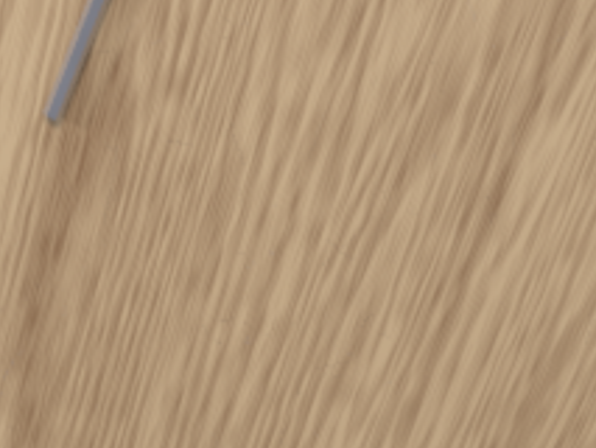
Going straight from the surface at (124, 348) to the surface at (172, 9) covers 0.111 m.
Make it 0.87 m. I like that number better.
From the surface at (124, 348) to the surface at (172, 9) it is 0.111 m.
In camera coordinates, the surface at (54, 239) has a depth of 0.347 m.
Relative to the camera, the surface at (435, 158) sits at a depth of 0.354 m.
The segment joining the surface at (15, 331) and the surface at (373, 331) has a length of 0.118 m.
